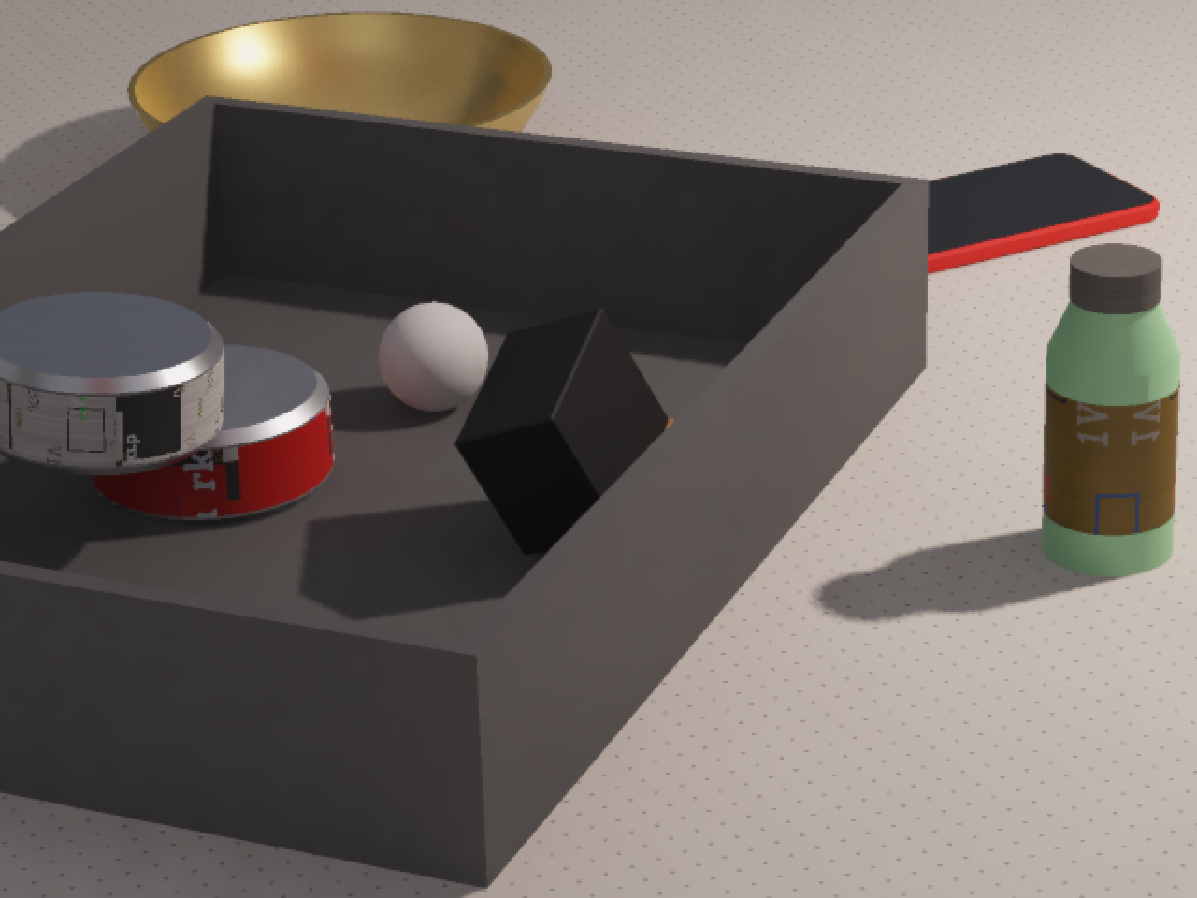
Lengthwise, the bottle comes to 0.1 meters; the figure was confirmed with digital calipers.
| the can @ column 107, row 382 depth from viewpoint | 1.1 meters |
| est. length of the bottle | 0.1 meters |
